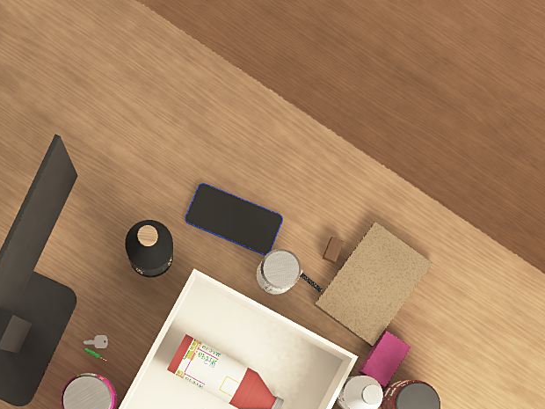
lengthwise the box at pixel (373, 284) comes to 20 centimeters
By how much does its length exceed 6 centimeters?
Going by the figure you gave, it's 14 centimeters.
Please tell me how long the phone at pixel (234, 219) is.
It's 18 centimeters long.
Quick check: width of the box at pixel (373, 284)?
14 centimeters wide.
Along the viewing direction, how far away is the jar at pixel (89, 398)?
The depth is 239 centimeters.
